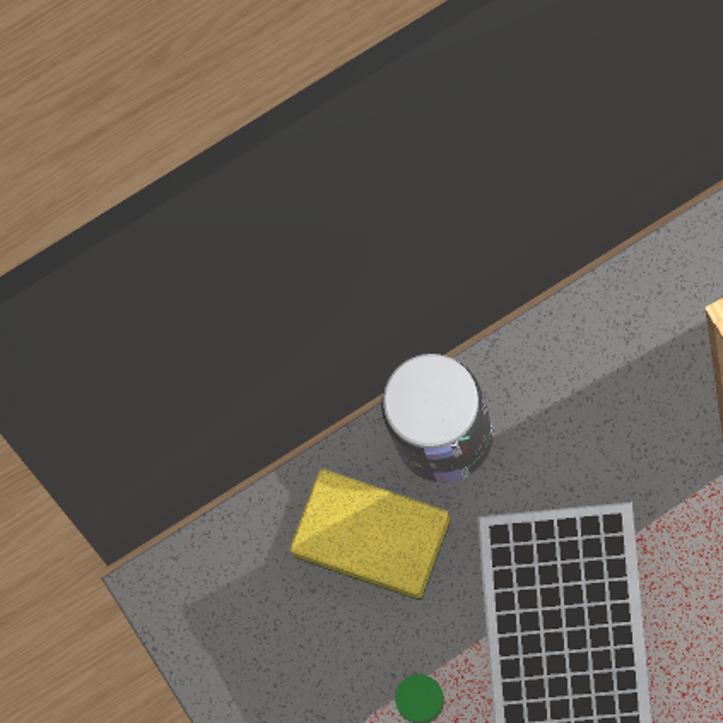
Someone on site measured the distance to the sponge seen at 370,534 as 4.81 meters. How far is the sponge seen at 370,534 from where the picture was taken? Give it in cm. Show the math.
Depth = 481.0 cm (given)
Answer: 481.0 cm
